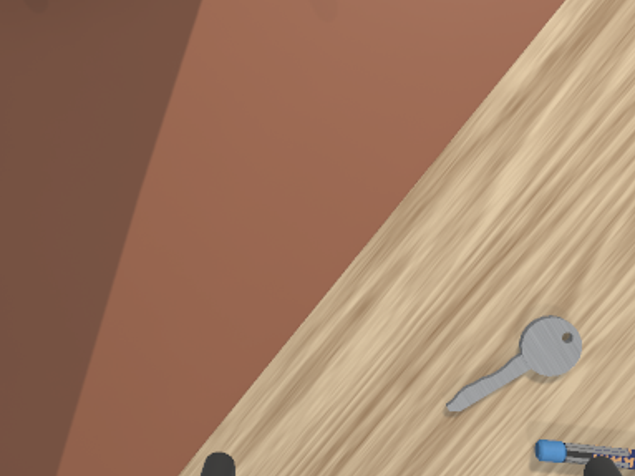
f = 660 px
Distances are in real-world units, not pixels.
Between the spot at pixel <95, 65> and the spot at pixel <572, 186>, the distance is 17.4 cm.
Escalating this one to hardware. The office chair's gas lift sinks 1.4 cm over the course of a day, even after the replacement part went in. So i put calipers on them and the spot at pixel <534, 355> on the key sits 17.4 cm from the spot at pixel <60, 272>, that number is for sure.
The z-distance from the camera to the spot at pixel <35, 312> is 24.5 cm.
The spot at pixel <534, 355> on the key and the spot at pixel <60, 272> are 17.4 cm apart.
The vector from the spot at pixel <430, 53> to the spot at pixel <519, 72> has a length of 3.2 cm.
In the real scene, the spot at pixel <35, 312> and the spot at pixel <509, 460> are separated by 18.3 cm, point to point.
